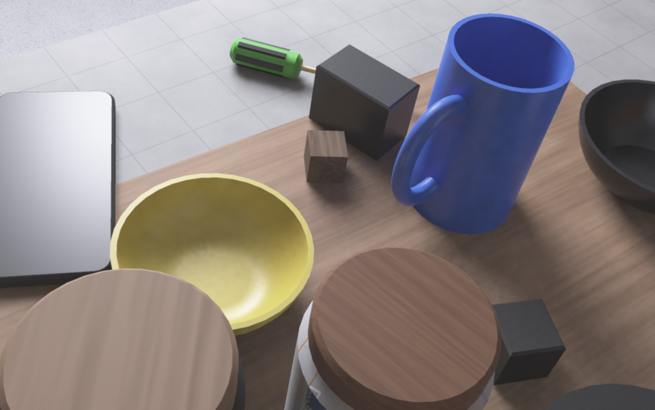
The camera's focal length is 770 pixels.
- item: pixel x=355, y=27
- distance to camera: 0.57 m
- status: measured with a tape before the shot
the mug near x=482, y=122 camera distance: 0.385 m.
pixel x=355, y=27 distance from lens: 0.57 m.
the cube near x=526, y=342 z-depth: 0.363 m.
